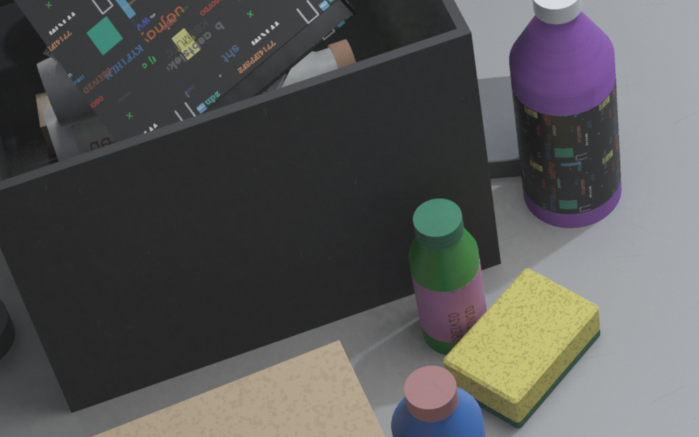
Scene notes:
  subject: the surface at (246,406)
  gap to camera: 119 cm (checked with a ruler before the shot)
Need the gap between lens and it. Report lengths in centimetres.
119
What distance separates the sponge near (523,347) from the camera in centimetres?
127.2
